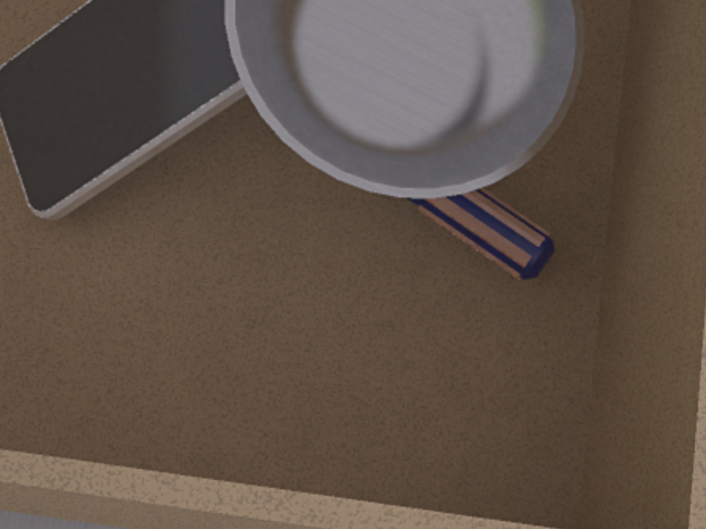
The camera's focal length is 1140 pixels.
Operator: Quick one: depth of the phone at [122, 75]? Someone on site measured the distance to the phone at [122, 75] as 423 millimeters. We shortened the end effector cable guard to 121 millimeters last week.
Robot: 423 millimeters
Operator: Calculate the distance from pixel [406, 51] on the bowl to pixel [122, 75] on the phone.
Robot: 109 millimeters
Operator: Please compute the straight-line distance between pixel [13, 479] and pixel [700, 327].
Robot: 155 millimeters
